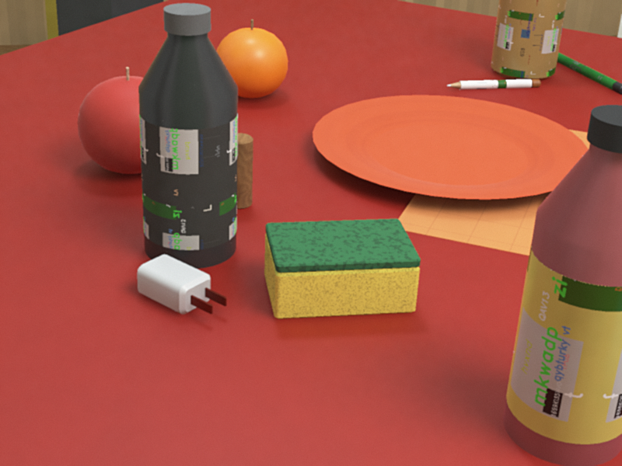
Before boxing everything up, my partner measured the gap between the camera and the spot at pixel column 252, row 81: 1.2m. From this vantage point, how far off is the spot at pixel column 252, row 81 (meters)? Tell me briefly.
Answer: It's 1.2m away.
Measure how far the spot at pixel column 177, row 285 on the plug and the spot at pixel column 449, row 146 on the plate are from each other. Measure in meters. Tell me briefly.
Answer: 0.448m
